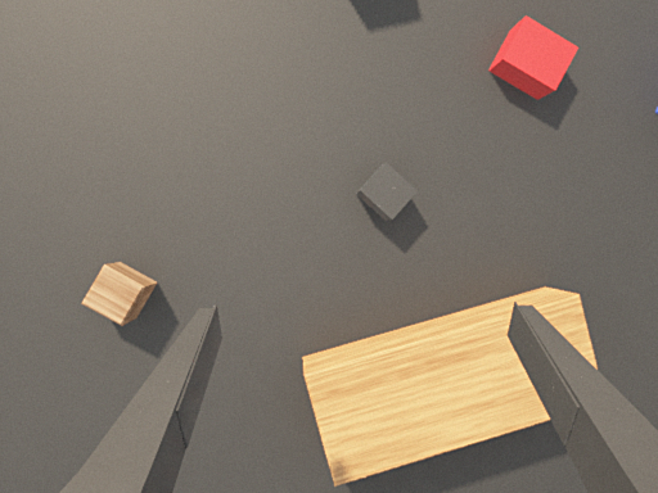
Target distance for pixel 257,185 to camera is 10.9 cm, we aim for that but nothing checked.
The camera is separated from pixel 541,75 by 25.5 cm.
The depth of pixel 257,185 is 26.4 cm.
